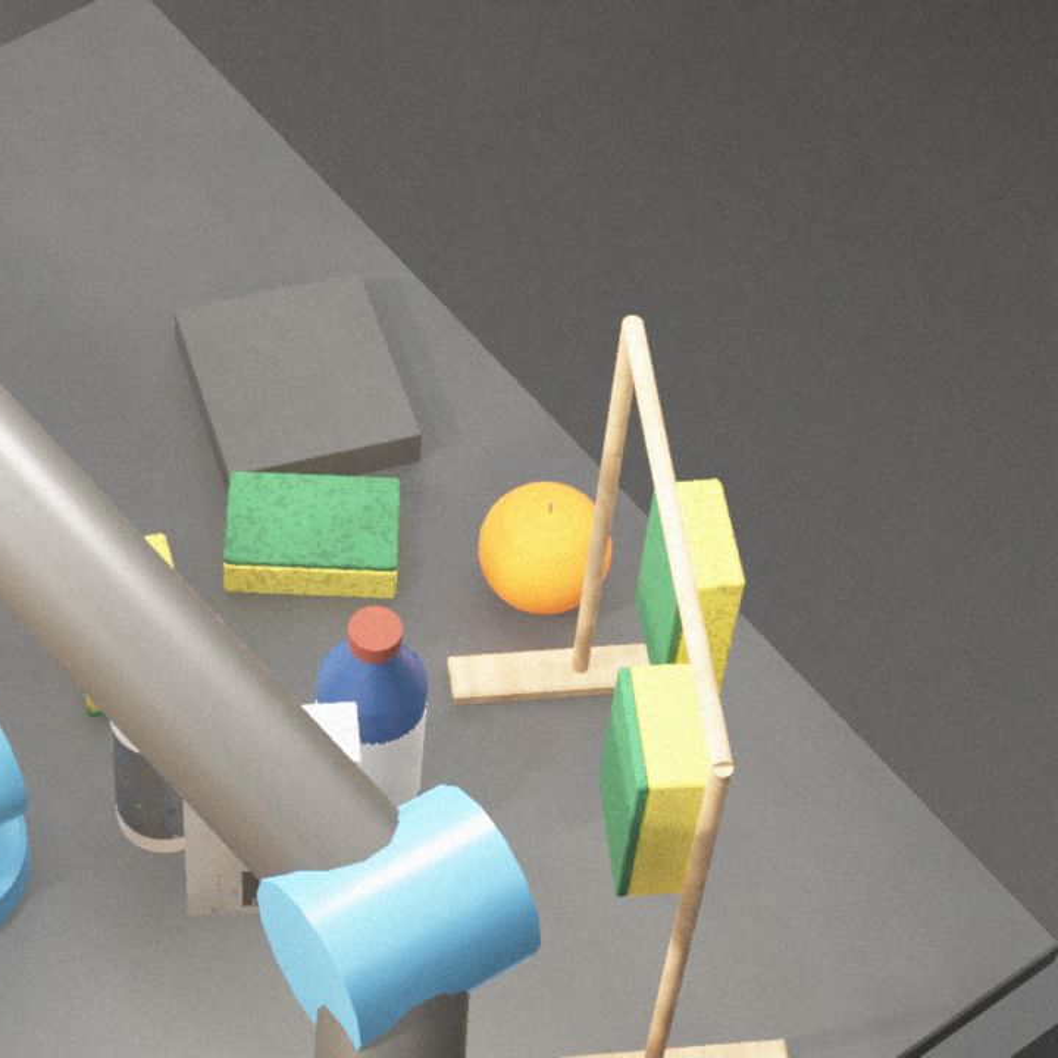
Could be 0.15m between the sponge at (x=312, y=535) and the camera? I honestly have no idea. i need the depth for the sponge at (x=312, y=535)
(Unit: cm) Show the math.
Actual span ≈ 10.7 cm
Edges: (226, 531), (396, 538)
Span in pixels = √((396 − 226)² + (538 − 531)²) = 170 px
Focal length ≈ 3010 px
Distance from the camera = focal length × actual span / span in pixels = 3010 × 10.7 / 170 = 189.5 cm
